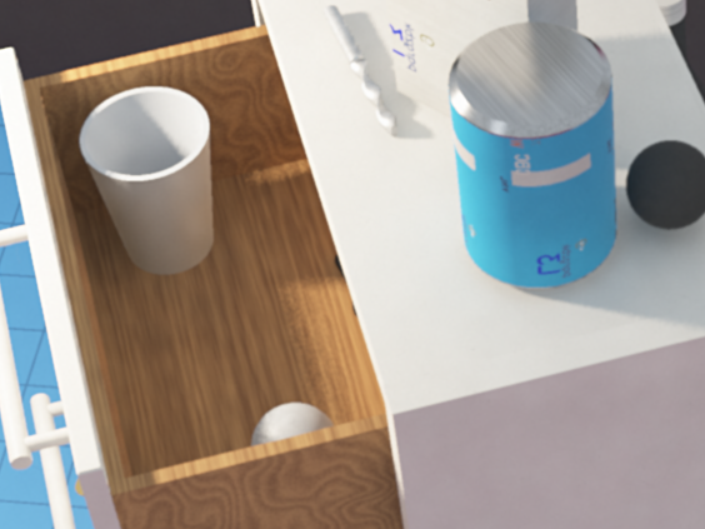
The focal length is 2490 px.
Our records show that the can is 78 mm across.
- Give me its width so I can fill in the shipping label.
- 78 mm wide.
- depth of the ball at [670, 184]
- Depth: 1262 mm.
